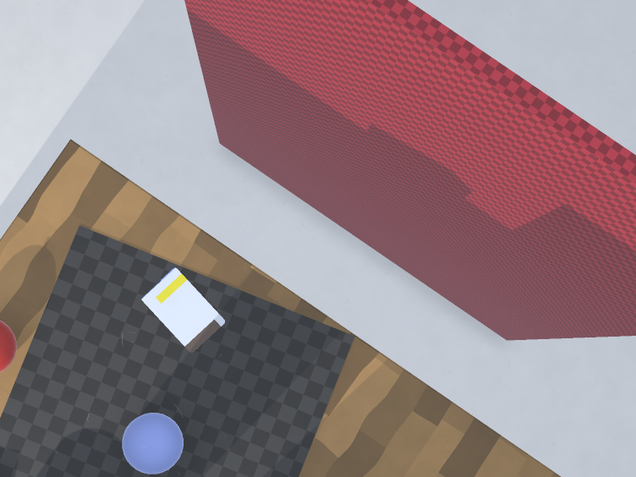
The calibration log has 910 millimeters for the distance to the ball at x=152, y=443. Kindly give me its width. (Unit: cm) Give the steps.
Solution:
Depth = 91.0 cm (from the question)
Edge pixels: (131, 464), (174, 421)
Span in the image = √((174 − 131)² + (464 − 421)²) = 61 px
Focal length ≈ 850 px
Actual span = depth × span in the image ÷ focal length = 91.0 × 61 ÷ 850 = 6.5 cm
